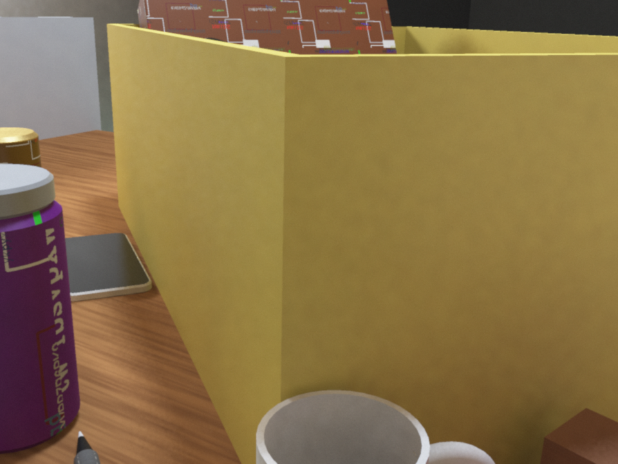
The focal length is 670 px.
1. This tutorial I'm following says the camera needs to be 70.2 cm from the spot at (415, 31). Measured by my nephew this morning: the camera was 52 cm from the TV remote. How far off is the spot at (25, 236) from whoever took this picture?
The spot at (25, 236) sits about 33.6 cm away.
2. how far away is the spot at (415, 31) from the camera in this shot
It's about 88.6 cm away.
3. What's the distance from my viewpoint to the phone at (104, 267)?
Around 61.7 cm.
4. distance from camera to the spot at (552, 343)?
I'd say 34.3 cm.
